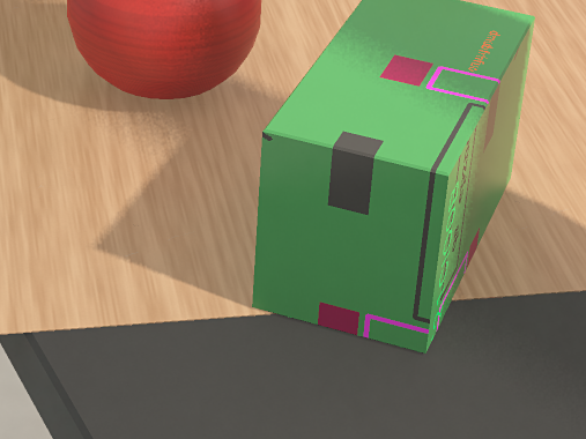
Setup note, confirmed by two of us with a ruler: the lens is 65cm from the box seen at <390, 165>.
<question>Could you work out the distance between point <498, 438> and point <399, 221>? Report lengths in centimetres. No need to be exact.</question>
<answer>9cm.</answer>
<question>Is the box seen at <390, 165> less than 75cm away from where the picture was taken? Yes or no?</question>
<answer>Yes.</answer>
